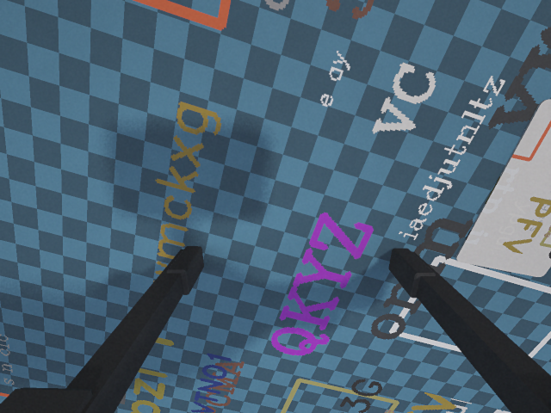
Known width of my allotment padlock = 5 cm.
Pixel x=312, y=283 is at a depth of 14 cm.
